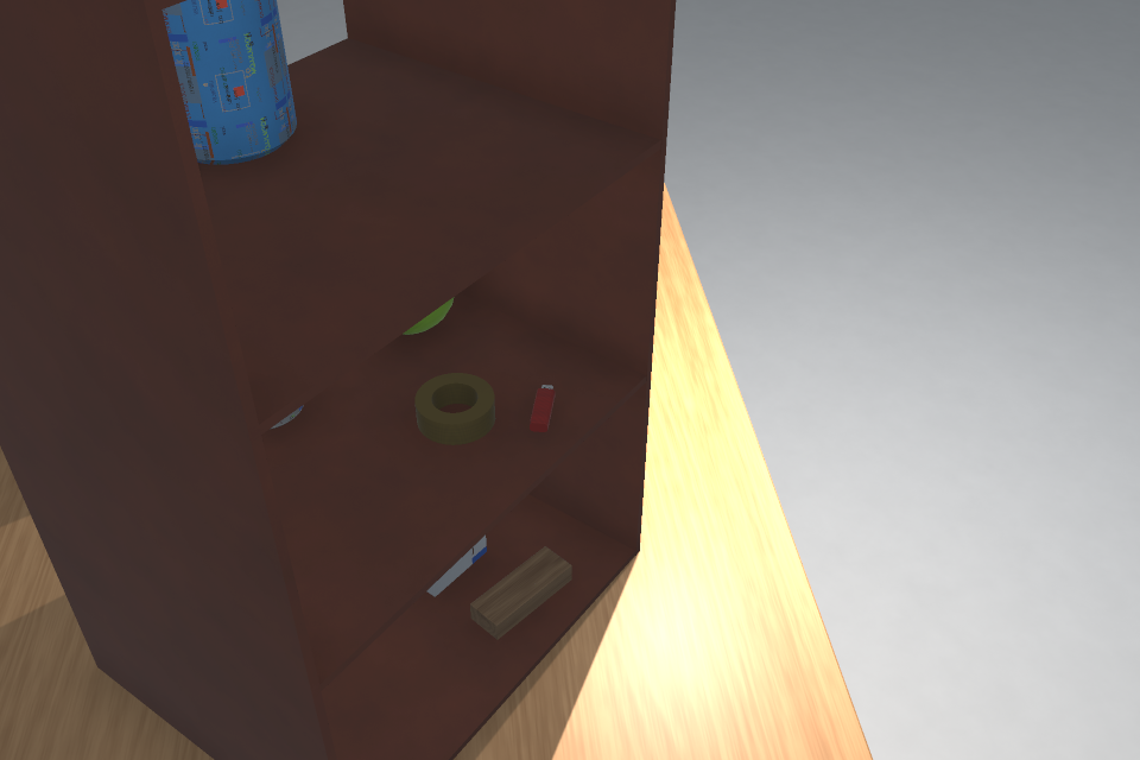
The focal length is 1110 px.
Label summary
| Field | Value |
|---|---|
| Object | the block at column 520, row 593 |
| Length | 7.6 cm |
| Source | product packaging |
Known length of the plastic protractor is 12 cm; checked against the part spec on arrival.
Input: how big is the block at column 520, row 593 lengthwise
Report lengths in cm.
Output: 7.6 cm
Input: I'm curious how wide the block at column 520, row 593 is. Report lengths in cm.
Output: 3 cm
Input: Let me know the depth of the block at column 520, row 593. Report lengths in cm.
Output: 75.8 cm
